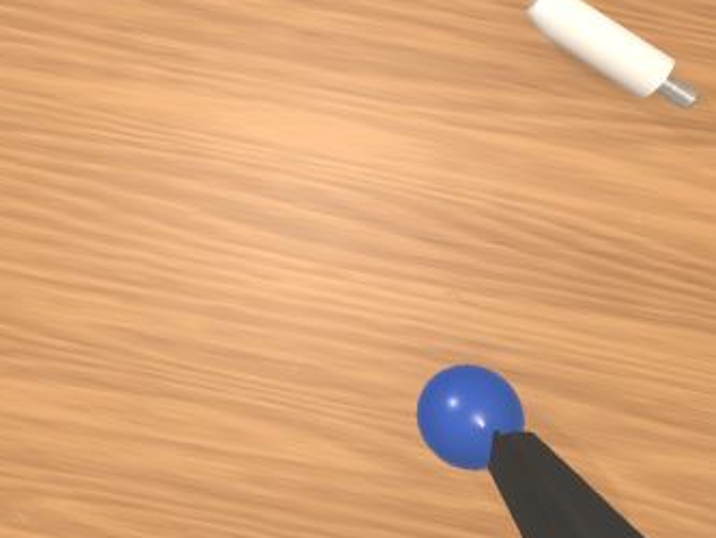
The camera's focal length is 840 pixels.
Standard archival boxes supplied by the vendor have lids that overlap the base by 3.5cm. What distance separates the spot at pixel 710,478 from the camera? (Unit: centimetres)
24.8cm.
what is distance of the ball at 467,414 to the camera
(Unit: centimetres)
21.1cm.
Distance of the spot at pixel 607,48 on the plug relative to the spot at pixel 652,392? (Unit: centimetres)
9.1cm.
